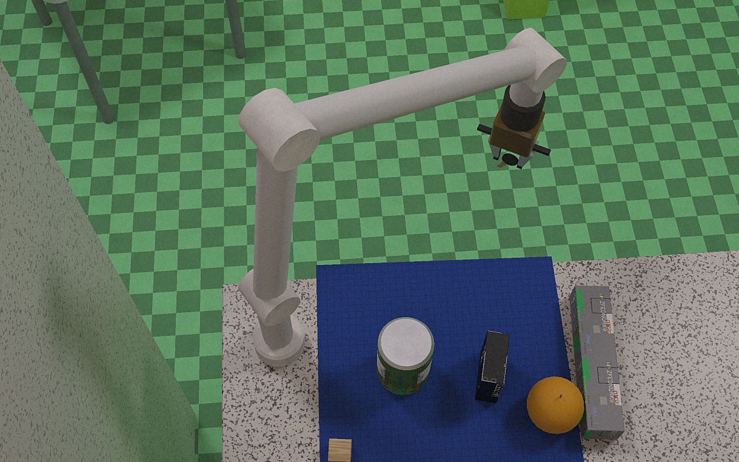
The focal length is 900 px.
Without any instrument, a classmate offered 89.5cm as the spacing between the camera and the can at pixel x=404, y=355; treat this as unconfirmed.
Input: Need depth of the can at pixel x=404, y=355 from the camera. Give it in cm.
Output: around 116.3cm
